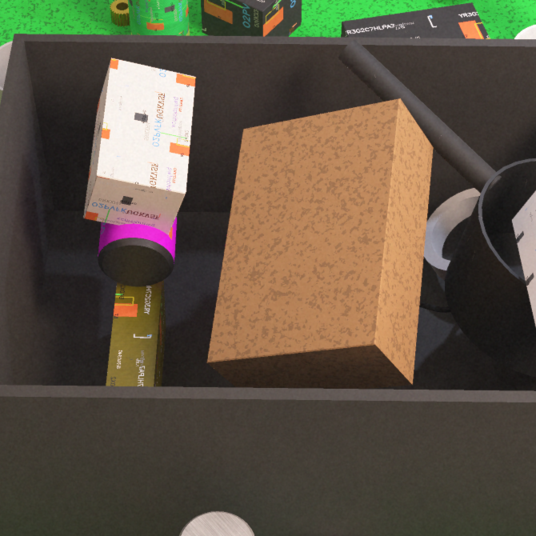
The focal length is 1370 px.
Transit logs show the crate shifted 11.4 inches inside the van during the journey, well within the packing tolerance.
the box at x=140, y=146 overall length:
5.4 inches
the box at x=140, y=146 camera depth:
44.7 inches
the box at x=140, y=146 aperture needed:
3.1 inches
